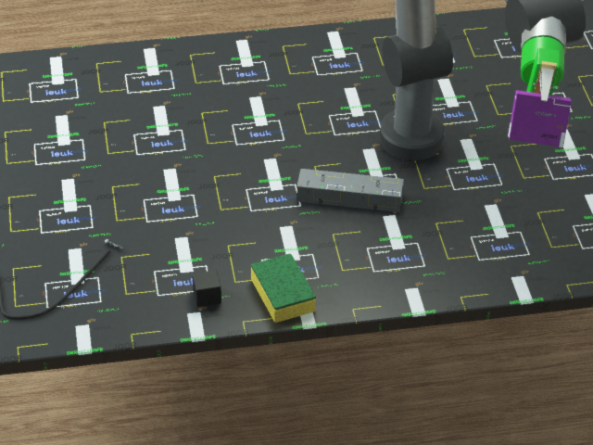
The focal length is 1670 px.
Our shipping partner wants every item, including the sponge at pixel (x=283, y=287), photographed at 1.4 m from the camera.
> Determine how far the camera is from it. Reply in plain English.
The z-distance from the camera to the sponge at pixel (x=283, y=287) is 2.67 m.
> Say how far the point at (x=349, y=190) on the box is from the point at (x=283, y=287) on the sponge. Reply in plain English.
The Euclidean distance from the point at (x=349, y=190) on the box to the point at (x=283, y=287) on the sponge measures 0.26 m.
